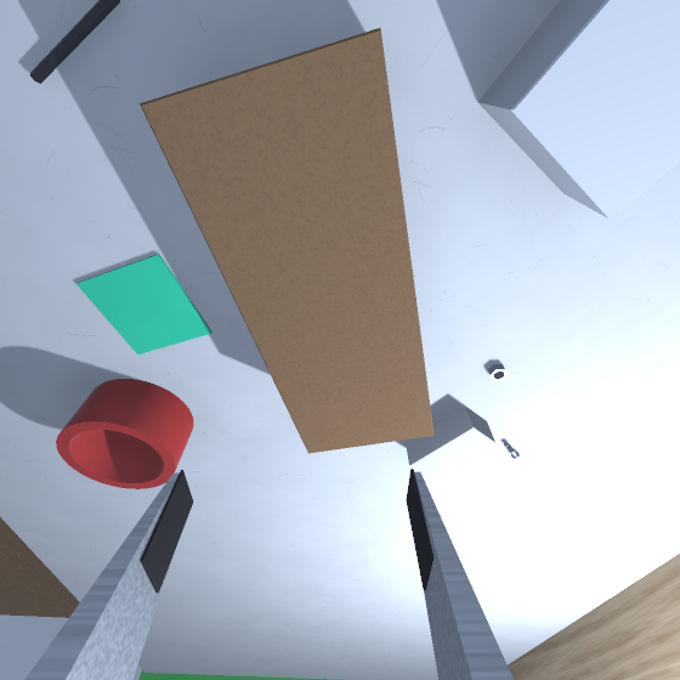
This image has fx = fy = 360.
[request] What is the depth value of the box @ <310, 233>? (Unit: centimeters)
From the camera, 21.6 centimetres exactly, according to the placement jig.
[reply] 21.6 centimetres
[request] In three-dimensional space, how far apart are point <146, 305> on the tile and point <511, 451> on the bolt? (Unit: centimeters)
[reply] About 46 centimetres
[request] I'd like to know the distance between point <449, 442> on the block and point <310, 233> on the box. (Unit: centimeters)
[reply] About 30.6 centimetres
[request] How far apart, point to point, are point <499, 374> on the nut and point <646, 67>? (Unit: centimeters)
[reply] About 27.3 centimetres
